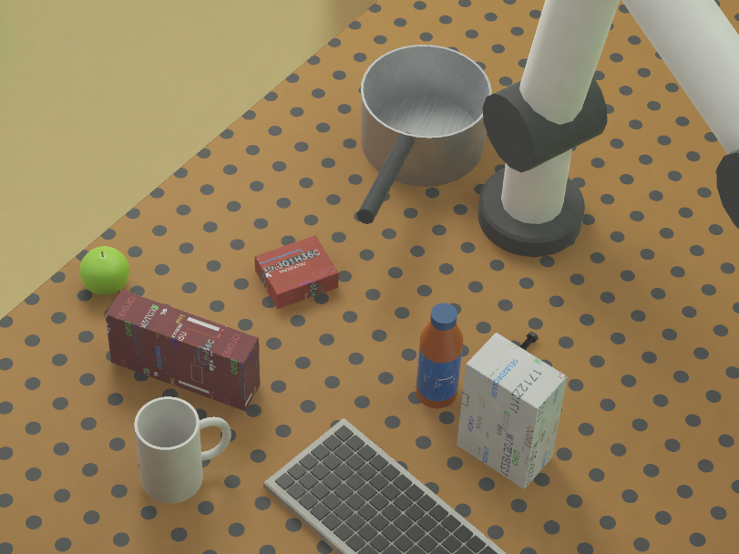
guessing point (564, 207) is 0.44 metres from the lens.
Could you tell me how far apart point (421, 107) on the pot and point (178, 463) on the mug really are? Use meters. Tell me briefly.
Just about 0.7 metres.
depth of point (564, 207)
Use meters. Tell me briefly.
The camera is 2.41 metres from point (564, 207).
